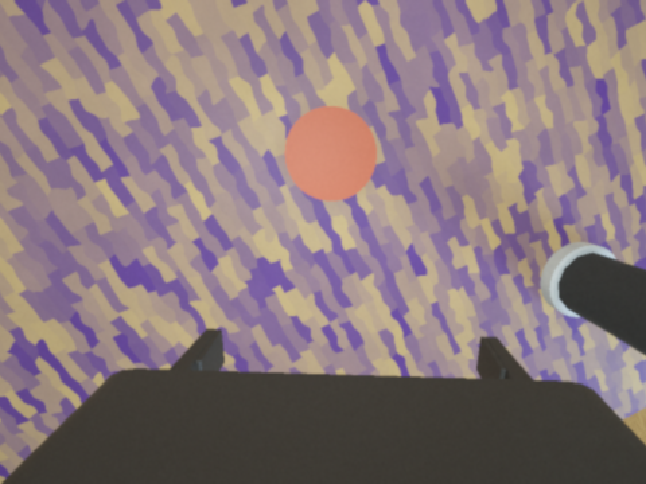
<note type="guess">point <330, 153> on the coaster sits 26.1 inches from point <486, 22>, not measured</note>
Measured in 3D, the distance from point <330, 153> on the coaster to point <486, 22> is 8 inches.
